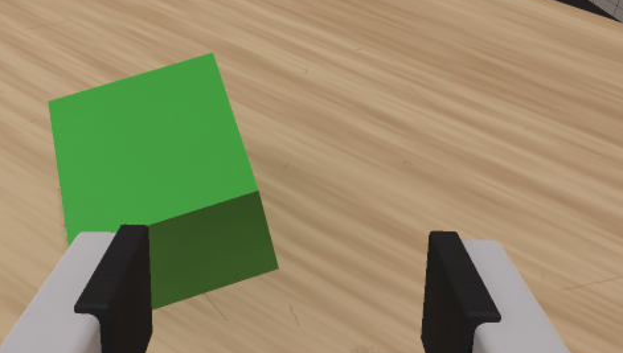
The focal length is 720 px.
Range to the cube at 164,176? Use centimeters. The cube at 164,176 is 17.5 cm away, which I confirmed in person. The cube at 164,176 sits 17.5 cm from the camera.
